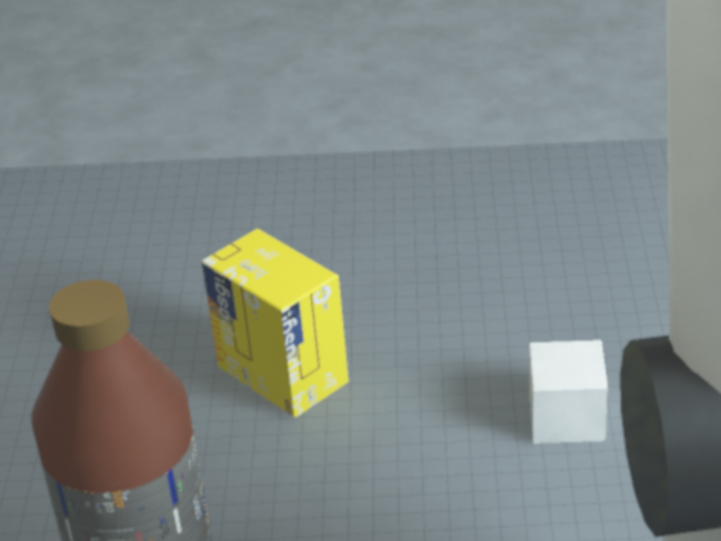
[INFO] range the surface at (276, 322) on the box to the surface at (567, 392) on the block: 15.4 centimetres
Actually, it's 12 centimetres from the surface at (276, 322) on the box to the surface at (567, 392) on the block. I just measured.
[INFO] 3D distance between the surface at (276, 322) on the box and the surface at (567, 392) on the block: 12 centimetres
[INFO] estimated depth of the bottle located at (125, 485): 54.3 centimetres
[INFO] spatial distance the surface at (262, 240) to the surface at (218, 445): 8.8 centimetres
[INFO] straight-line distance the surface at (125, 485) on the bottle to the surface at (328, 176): 32.5 centimetres
